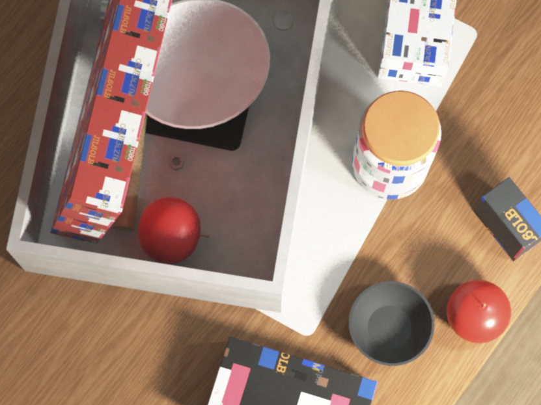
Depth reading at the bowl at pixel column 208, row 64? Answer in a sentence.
Relative to the camera, the bowl at pixel column 208, row 64 sits at a depth of 1.65 metres.

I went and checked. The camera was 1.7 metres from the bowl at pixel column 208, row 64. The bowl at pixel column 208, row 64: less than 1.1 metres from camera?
no

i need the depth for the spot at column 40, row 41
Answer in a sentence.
The distance from the camera to the spot at column 40, row 41 is 1.73 metres.

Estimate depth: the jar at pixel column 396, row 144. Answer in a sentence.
The depth of the jar at pixel column 396, row 144 is 1.54 metres.

